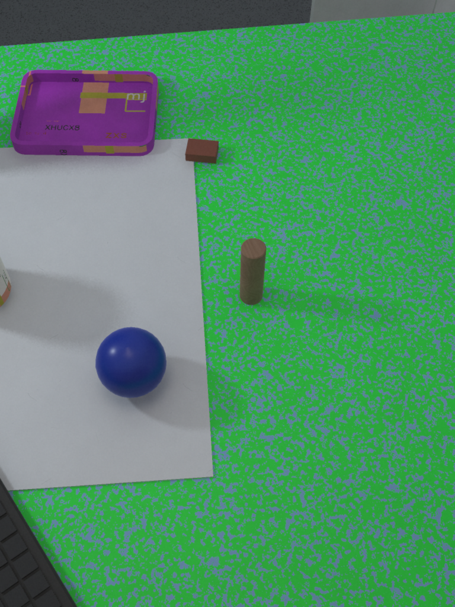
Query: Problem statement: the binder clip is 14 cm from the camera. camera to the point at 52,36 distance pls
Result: 205.4 cm
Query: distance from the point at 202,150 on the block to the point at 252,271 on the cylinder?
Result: 21.3 cm
